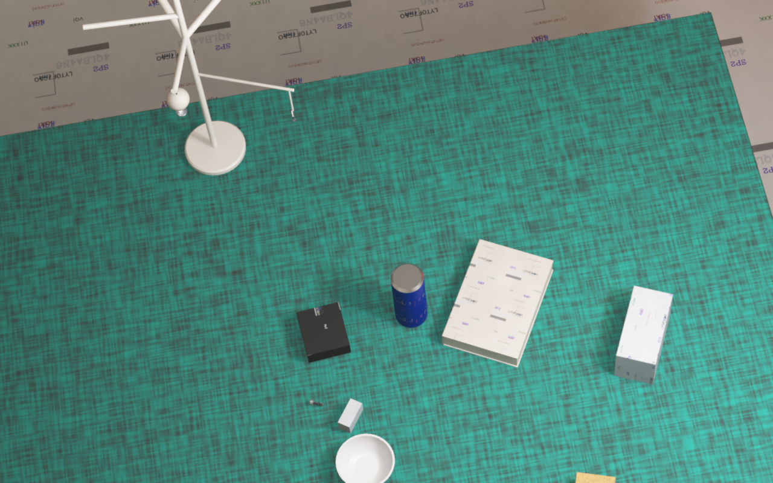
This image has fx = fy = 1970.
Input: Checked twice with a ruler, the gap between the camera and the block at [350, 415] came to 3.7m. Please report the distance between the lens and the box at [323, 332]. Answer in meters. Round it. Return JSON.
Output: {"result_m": 3.8}
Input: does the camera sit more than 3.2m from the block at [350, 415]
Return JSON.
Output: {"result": true}
